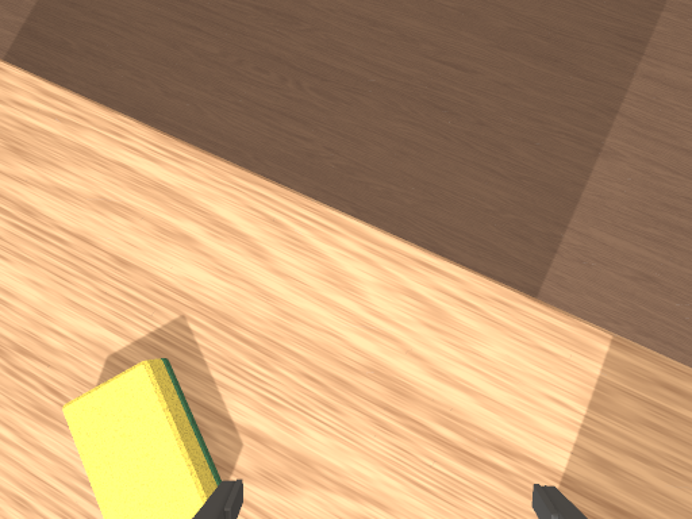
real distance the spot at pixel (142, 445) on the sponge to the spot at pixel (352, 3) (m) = 1.35
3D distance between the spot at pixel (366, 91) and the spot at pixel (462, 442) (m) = 1.149
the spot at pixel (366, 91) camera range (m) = 1.241
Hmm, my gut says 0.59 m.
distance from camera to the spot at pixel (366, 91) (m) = 1.241
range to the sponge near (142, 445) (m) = 0.237
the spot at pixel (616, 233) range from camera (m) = 1.107
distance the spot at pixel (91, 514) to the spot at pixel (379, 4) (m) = 1.366
